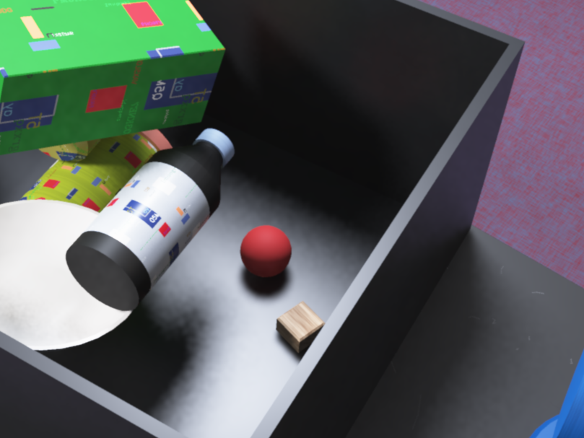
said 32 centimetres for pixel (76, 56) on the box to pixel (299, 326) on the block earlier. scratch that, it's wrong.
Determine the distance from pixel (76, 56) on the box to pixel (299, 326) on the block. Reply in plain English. A straight line from pixel (76, 56) on the box to pixel (299, 326) on the block would be 28.7 centimetres long.
